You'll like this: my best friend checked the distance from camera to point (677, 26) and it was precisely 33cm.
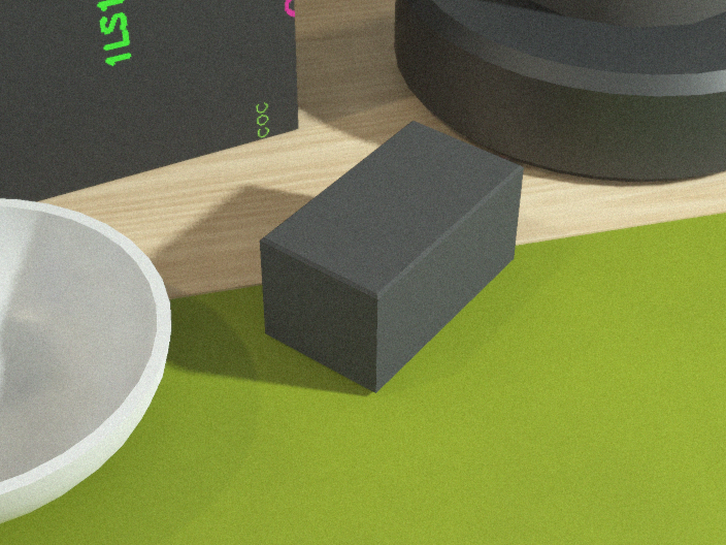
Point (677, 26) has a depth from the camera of 33cm.
